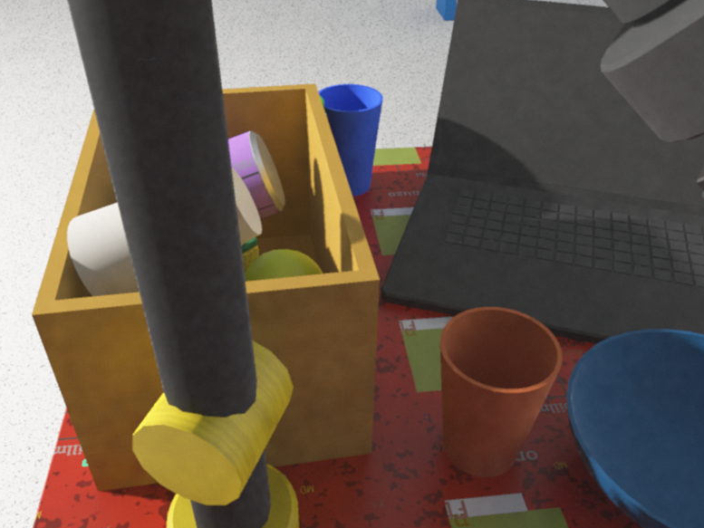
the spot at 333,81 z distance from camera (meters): 2.758
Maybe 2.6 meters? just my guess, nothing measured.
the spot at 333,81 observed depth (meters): 2.758
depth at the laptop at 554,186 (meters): 0.786
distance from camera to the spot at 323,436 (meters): 0.487
